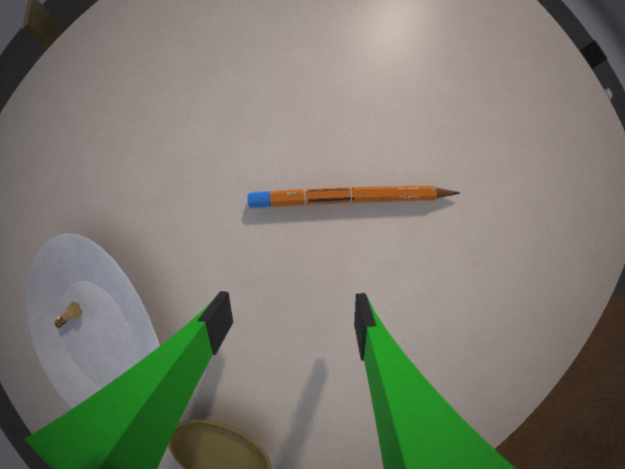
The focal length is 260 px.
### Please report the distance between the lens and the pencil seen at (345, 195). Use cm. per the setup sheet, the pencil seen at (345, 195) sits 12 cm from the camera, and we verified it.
From what you told me, 12 cm.

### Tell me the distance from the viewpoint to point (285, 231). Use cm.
12.6 cm.

